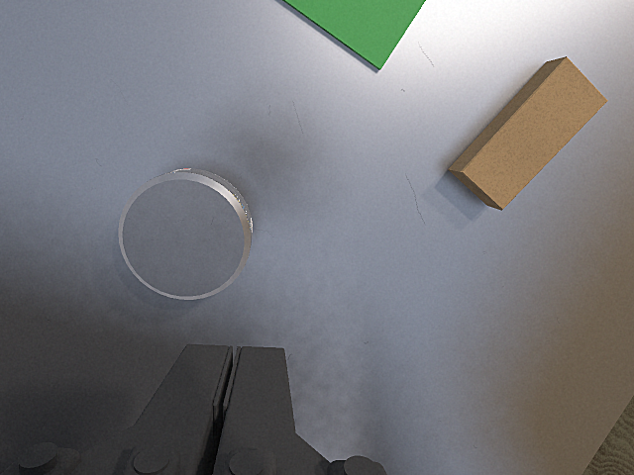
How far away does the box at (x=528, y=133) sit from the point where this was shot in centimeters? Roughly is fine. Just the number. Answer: 27
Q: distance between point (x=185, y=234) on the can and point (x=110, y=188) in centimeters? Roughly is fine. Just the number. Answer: 7
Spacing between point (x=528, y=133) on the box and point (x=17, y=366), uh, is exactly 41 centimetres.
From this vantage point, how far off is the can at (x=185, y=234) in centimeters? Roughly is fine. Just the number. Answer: 25
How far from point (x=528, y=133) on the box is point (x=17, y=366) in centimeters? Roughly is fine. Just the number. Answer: 41
